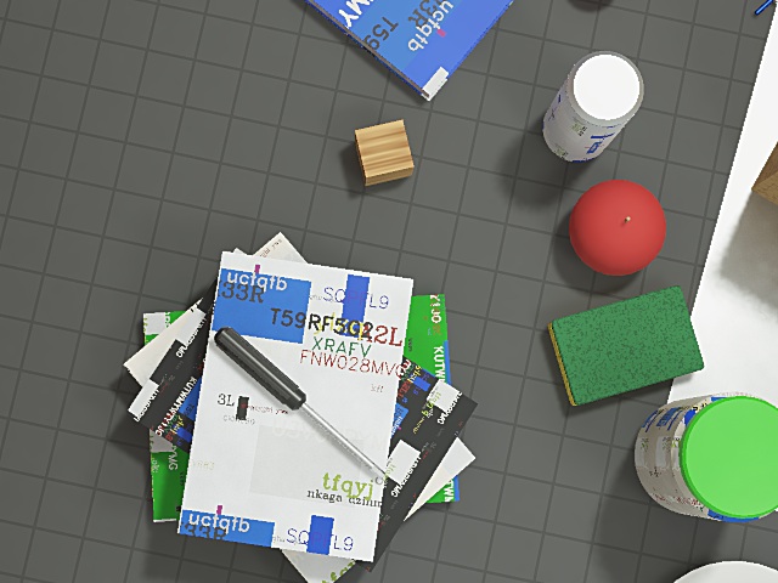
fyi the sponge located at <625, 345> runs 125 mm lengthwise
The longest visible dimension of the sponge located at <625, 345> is 125 mm.
